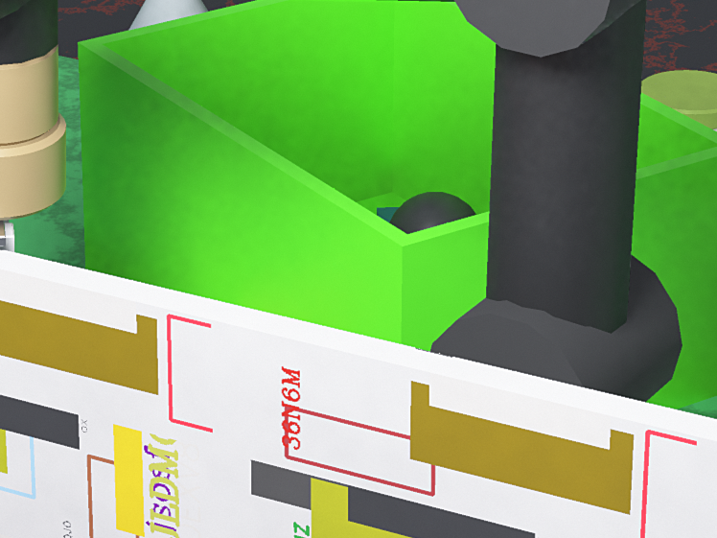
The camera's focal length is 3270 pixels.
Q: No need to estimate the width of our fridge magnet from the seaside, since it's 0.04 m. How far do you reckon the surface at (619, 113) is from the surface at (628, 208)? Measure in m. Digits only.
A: 0.06
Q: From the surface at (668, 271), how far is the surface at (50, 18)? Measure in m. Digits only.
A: 0.43
